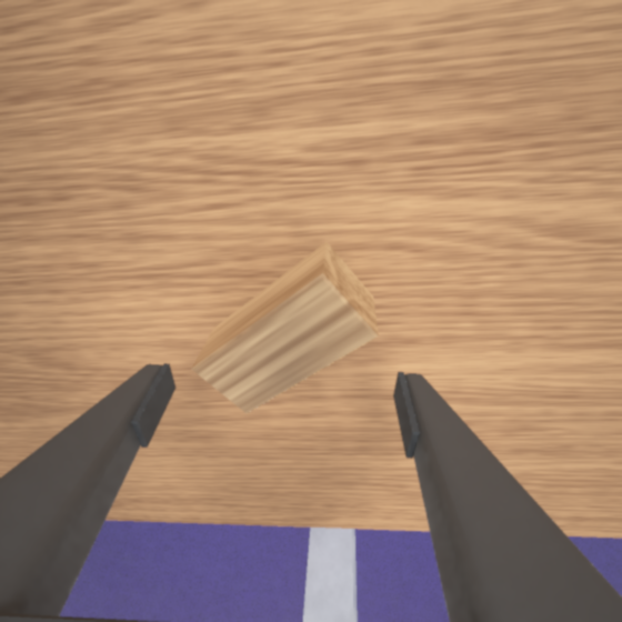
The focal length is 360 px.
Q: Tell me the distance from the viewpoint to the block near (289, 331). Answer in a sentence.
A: The depth of the block near (289, 331) is 4.7 in.
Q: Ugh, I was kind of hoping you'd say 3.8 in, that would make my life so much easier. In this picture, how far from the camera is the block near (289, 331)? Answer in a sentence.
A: The block near (289, 331) has a depth from the camera of 4.7 in.
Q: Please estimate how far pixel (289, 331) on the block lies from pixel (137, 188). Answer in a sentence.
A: The segment joining pixel (289, 331) on the block and pixel (137, 188) has a length of 3 in.
